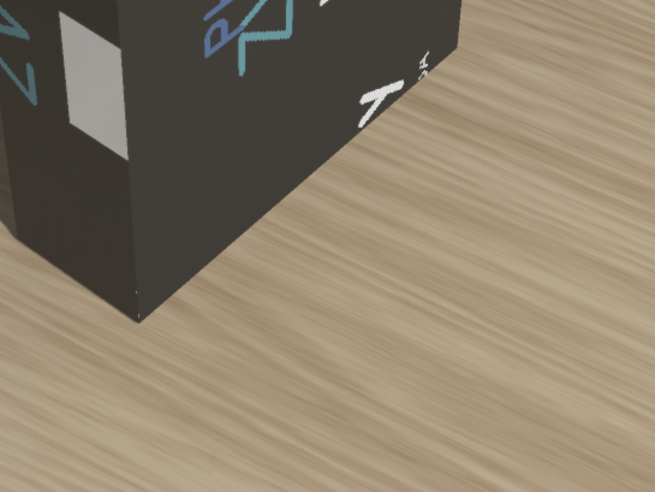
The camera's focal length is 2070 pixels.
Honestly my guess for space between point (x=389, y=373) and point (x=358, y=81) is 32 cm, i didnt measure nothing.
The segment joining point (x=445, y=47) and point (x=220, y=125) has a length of 6.5 cm.
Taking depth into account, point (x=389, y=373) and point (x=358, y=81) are 5.3 cm apart.
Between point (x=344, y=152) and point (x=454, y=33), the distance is 3.2 cm.
